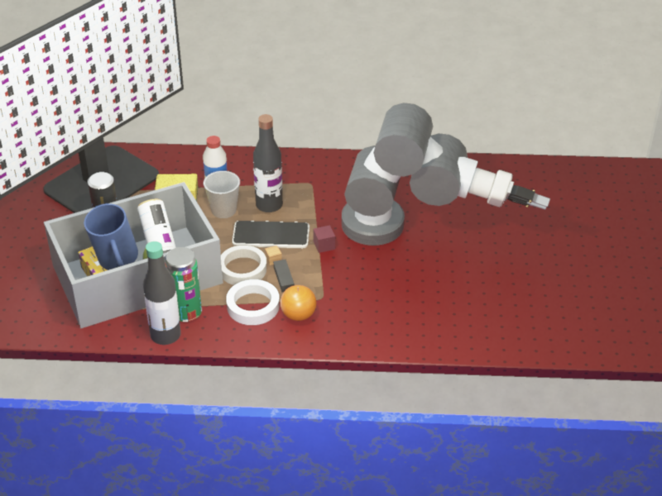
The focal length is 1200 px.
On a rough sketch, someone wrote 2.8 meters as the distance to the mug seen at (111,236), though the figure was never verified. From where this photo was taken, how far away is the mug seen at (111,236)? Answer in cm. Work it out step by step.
Real span ≈ 8.0 cm
Opposite edges: (91, 242), (130, 229)
Apparent span = √((130 − 91)² + (242 − 229)²) = 41 px
Distance = focal length × real span / apparent span = 1200 × 8.0 / 41 = 234.1 cm
